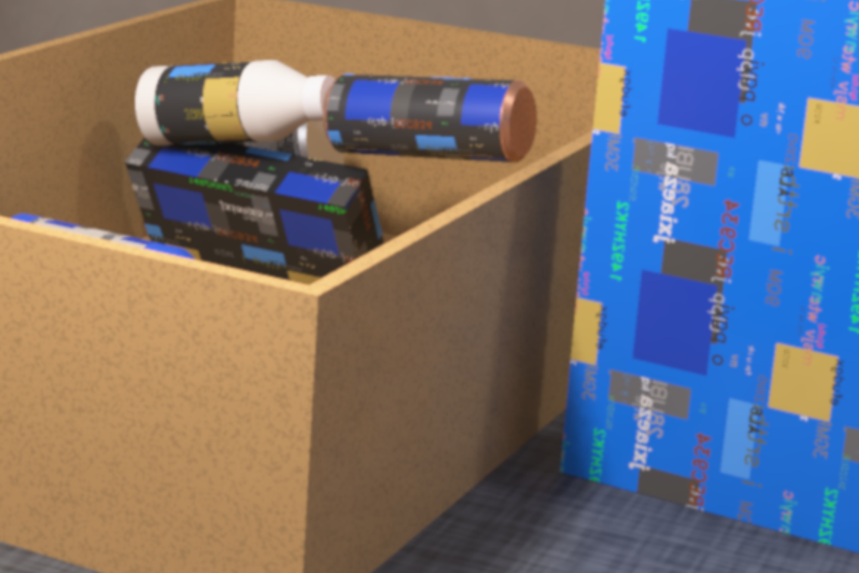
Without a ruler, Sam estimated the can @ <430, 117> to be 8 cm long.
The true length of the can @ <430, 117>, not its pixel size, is 14 cm.
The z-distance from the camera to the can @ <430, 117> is 130 cm.
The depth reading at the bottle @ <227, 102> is 136 cm.
